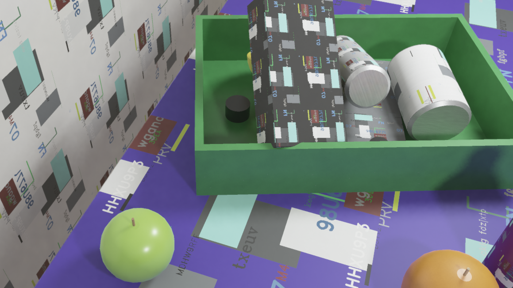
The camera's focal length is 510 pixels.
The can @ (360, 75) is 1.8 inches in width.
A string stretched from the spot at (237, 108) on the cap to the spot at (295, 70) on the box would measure 4.7 inches.
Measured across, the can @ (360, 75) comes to 1.8 inches.
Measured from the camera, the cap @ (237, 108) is 25 inches away.
